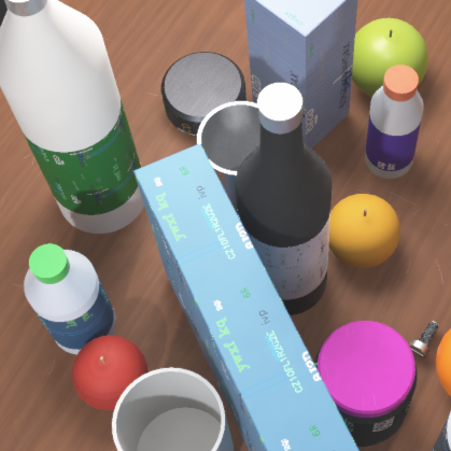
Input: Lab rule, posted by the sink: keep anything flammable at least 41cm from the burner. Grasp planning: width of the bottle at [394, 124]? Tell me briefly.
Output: Roughly 4.6cm.
